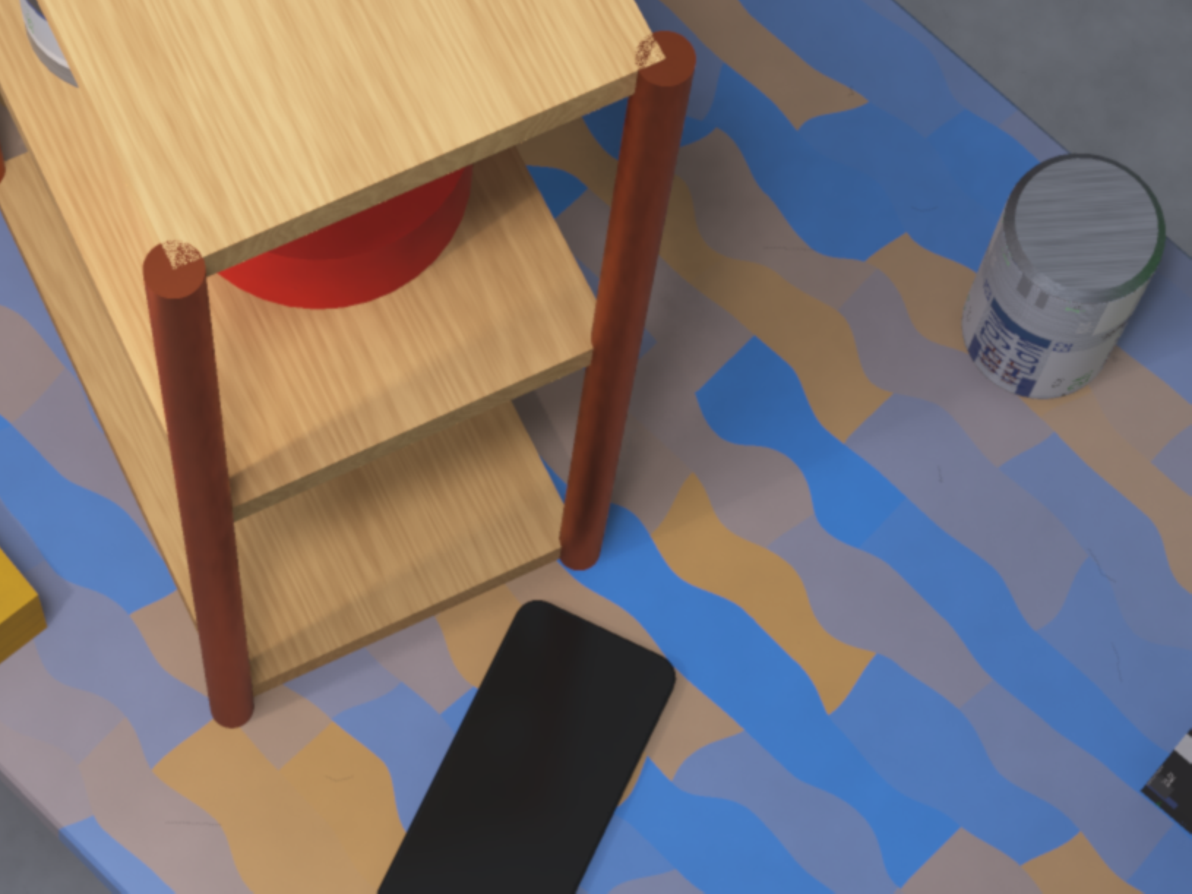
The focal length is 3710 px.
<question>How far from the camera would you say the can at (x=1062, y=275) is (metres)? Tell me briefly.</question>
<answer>The depth at the can at (x=1062, y=275) is 1.49 metres.</answer>
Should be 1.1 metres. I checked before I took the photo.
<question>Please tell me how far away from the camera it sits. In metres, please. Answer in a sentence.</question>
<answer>The range from the camera to the can at (x=1062, y=275) is 1.1 metres.</answer>
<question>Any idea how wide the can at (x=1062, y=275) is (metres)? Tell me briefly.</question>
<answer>Width-wise, the can at (x=1062, y=275) comes in at 0.05 metres.</answer>
